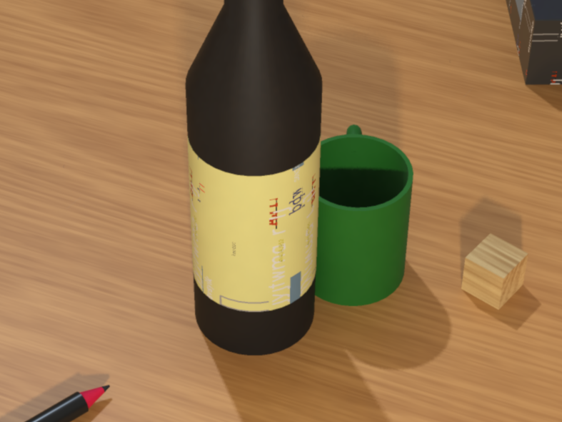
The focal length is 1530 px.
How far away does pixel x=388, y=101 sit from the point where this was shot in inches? 44.3 inches.
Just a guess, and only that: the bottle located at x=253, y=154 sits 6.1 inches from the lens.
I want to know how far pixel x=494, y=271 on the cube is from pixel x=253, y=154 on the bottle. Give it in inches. 8.2 inches.
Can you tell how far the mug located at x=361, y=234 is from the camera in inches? 36.8 inches.
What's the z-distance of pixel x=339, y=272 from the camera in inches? 37.7 inches.
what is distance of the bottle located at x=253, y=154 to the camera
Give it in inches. 32.8 inches.
